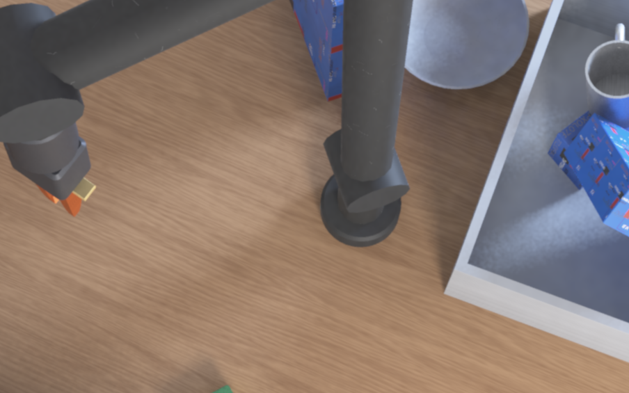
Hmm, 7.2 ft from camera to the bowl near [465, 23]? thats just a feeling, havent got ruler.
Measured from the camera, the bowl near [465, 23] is 6.1 ft away.
